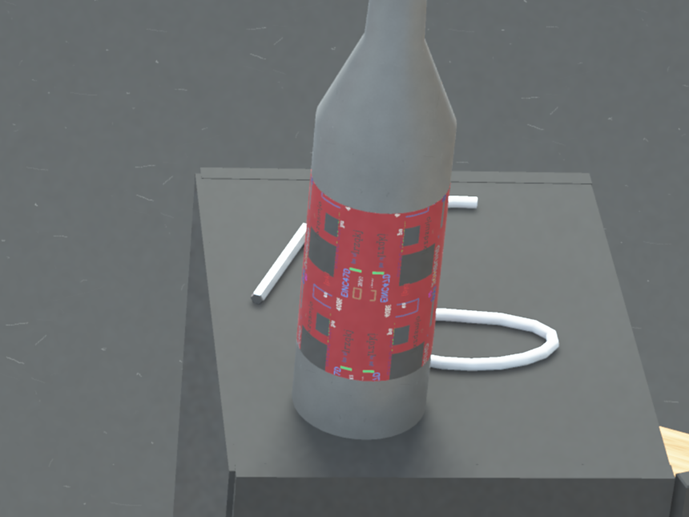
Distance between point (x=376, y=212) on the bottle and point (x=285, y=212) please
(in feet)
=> about 0.9 ft
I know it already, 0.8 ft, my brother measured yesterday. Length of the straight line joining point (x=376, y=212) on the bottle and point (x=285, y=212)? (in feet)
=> 0.8 ft
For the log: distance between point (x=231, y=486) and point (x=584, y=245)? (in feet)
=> about 0.9 ft
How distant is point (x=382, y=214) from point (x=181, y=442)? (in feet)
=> about 1.2 ft
